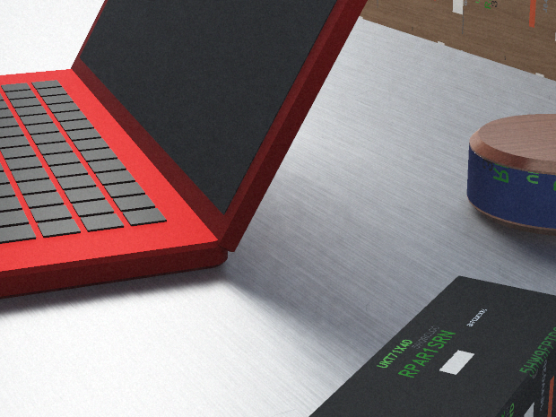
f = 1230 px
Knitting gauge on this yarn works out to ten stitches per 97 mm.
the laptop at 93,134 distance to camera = 663 mm.
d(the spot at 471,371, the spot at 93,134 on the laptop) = 354 mm.
